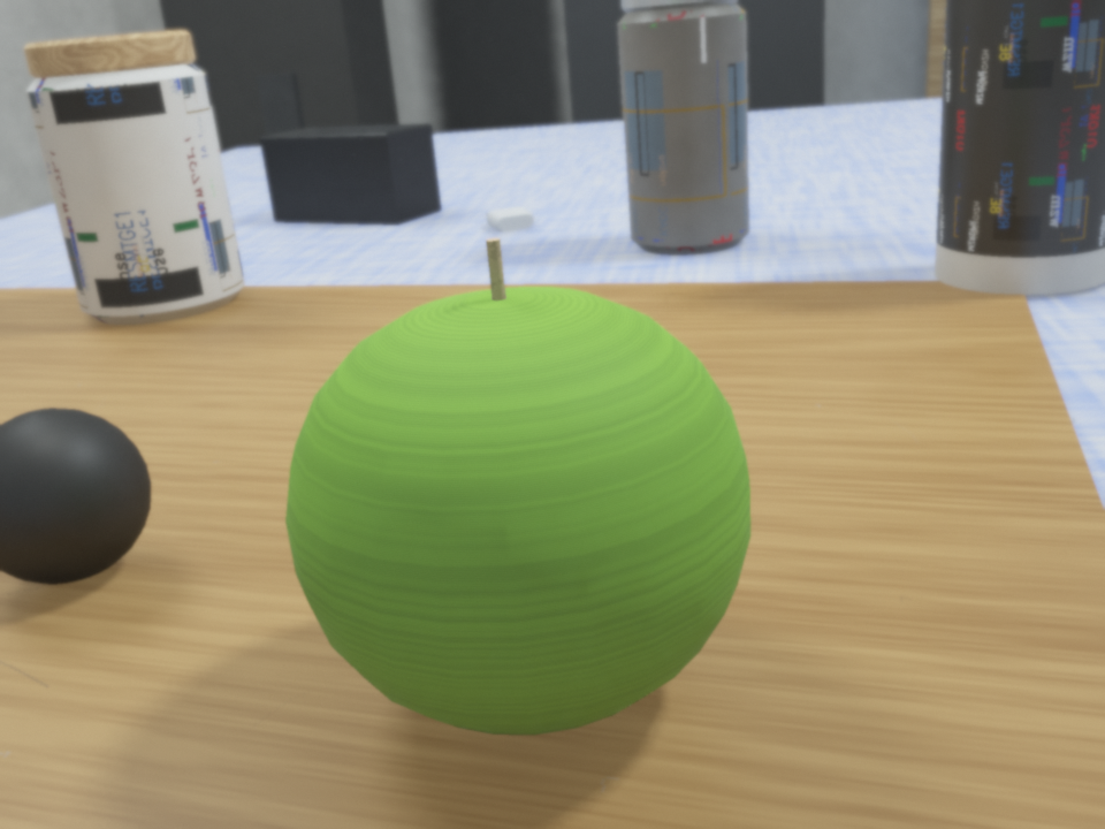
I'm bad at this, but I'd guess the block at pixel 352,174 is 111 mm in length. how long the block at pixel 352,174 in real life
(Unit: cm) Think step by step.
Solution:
Depth ≈ 73.6 cm
Opposite edges: (266, 179), (436, 173)
Span in pixels = √((436 - 266)² + (179 - 173)²) = 170 px
Focal length ≈ 1050 px
Actual span = depth × span in pixels / focal length = 73.6 × 170 / 1050 = 11.9 cm
